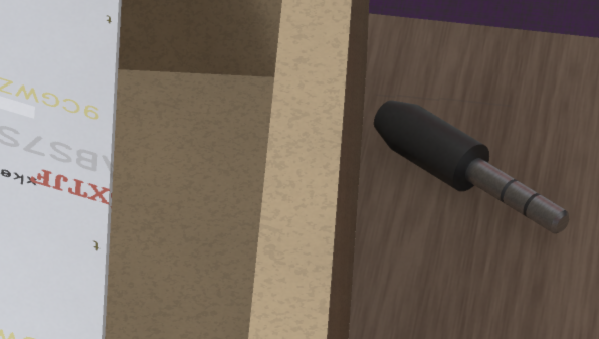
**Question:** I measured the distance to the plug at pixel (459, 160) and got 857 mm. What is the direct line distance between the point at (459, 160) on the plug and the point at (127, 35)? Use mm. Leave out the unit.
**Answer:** 94

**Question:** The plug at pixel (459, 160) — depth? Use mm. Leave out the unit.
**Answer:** 857

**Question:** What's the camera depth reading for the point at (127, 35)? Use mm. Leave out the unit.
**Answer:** 891

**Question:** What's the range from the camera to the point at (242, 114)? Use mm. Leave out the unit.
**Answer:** 884

